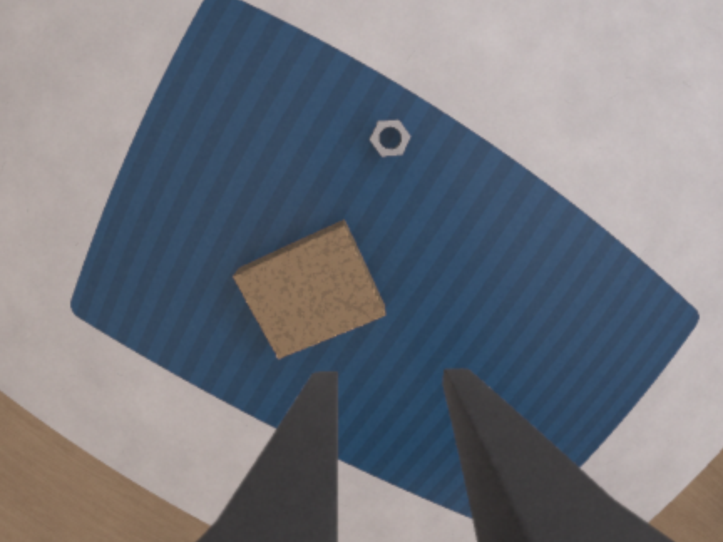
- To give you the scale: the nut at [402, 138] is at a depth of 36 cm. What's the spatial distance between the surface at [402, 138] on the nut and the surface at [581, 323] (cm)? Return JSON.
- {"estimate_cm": 22.9}
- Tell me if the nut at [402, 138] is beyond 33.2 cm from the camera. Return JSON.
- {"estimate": true}
